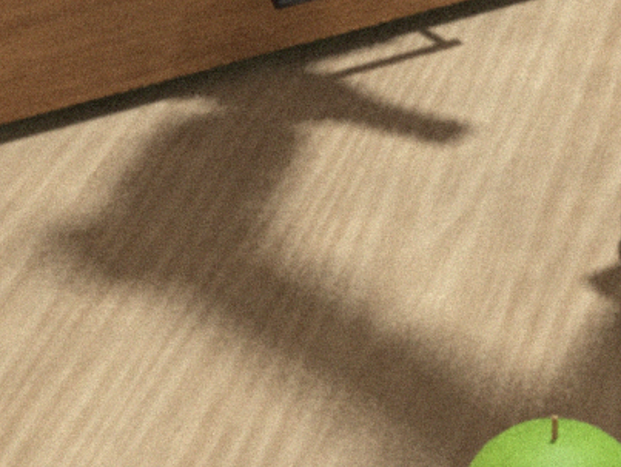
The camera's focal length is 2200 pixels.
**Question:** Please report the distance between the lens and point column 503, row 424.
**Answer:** 102 cm

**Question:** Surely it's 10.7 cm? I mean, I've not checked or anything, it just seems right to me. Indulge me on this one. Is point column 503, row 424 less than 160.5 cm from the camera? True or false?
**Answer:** true

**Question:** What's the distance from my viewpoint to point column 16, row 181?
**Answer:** 126.4 cm

